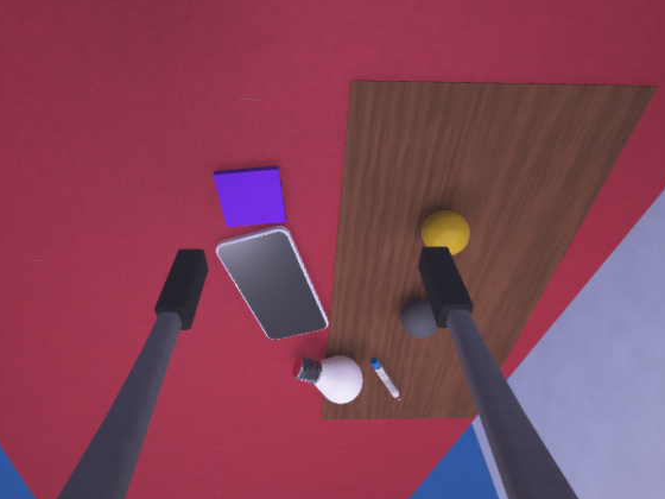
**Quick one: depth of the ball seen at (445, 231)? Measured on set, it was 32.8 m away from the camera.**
32.8 m can't be right. It looks like about 32.8 cm.

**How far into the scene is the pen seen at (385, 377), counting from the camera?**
Its depth is about 51 cm.

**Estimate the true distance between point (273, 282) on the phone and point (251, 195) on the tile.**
10.3 cm

